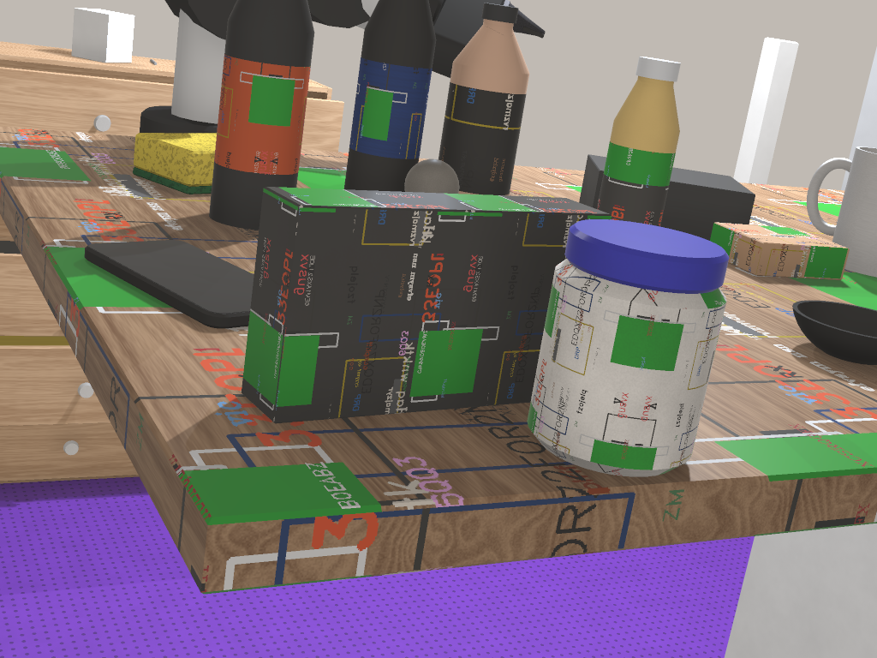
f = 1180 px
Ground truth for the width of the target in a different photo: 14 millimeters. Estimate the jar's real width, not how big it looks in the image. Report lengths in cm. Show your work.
Distance ~ 49.5 cm
Endpoints: (544, 332), (711, 365)
Size in pixels = sqrt((711 - 544)**2 + (365 - 332)**2) = 170 px
True size = distance * size in pixels / focal length = 49.5 * 170 / 1180 = 7.1 cm
